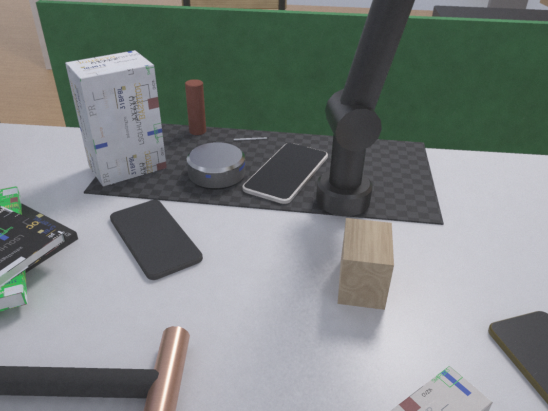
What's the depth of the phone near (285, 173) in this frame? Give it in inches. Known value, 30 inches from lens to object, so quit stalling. 30 inches
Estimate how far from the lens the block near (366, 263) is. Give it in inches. 20.5 inches
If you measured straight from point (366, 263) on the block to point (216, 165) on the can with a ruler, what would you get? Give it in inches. 11.6 inches
